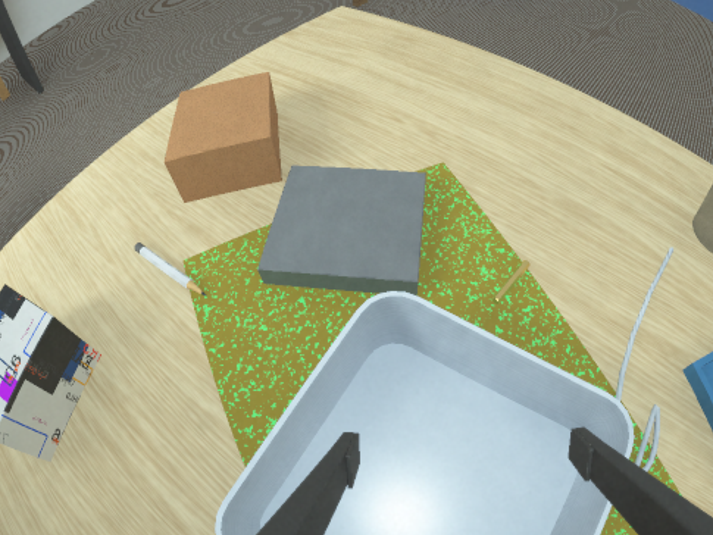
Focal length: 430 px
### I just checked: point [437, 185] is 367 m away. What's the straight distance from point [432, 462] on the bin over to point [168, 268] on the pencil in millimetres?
Around 244 millimetres, point to point.

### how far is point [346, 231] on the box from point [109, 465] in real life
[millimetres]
Approximately 243 millimetres.

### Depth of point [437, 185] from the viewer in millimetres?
That 367 m doesn't fit this picture. I'd estimate 367 millimetres.

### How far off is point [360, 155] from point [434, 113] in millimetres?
My estimate is 98 millimetres.

